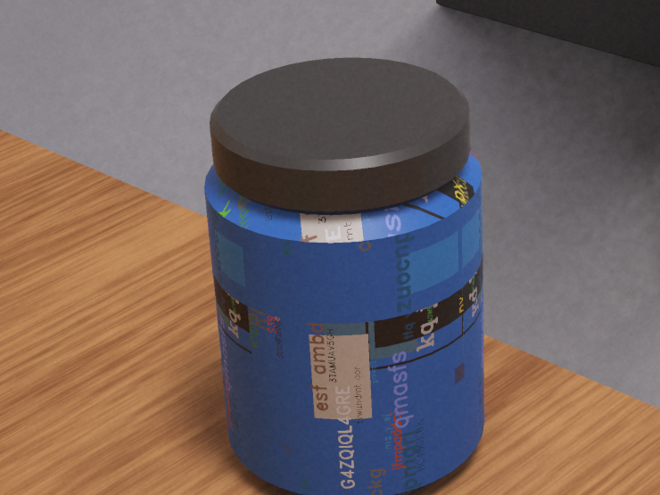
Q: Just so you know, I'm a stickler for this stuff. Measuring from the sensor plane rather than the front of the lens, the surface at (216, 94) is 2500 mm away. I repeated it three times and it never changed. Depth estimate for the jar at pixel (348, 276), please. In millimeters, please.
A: 430 mm from the camera.
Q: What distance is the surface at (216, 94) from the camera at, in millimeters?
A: 2500 mm, going by the figure you gave.
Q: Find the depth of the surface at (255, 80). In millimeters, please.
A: 463 mm.
